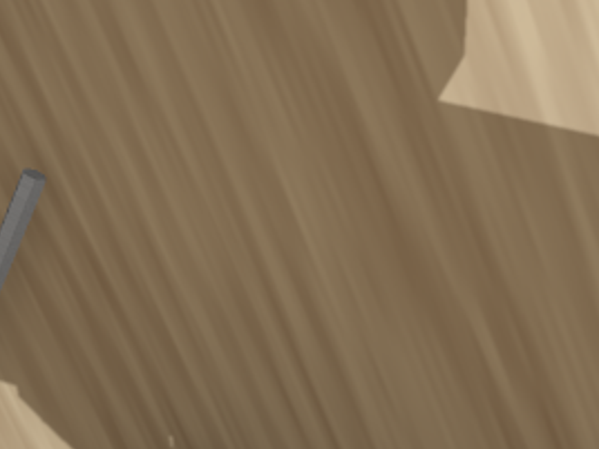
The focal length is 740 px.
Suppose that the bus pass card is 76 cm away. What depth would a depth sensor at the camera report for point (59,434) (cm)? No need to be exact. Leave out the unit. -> 12
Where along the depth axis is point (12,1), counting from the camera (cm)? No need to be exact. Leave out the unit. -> 10
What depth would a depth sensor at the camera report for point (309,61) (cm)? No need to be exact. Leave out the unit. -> 9
